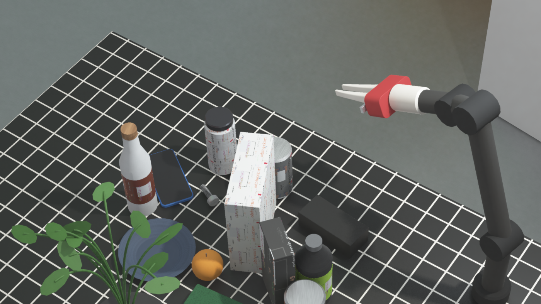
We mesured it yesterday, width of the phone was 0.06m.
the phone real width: 0.06m
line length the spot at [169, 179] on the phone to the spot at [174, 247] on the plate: 0.16m
